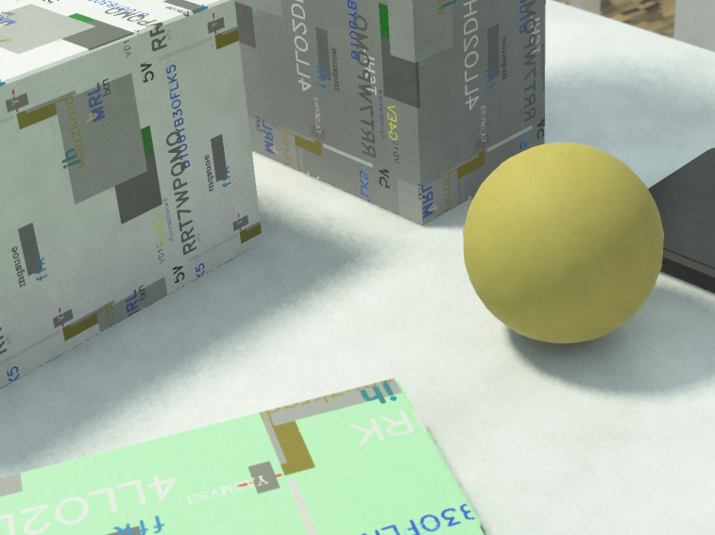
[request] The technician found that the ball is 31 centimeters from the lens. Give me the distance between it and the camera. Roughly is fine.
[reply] 31 centimeters
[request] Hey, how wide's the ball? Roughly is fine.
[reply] 5 centimeters
